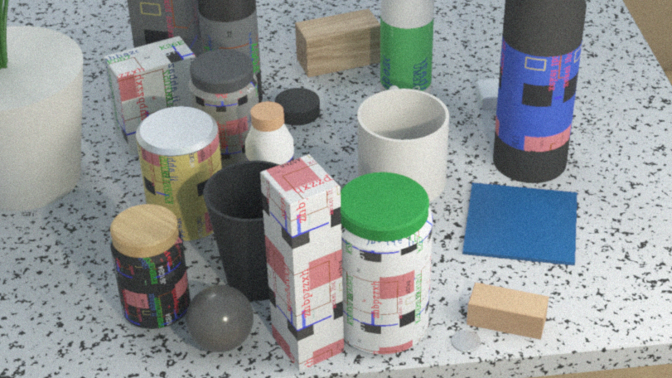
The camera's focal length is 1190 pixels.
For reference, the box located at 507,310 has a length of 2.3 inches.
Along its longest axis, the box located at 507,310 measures 2.3 inches.
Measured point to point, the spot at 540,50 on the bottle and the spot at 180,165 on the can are 11.9 inches apart.
